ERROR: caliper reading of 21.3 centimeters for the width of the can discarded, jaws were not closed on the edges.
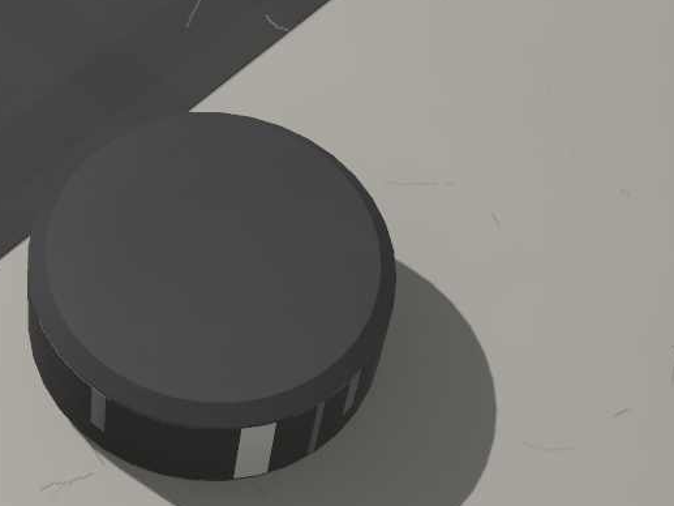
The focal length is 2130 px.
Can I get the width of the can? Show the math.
Depth ≈ 48.4 cm
Edges: (28, 296), (394, 296)
Apparent span = 394 - 28 = 366 px
Actual span = depth × apparent span / focal length = 48.4 × 366 / 2130 = 8.3 cm
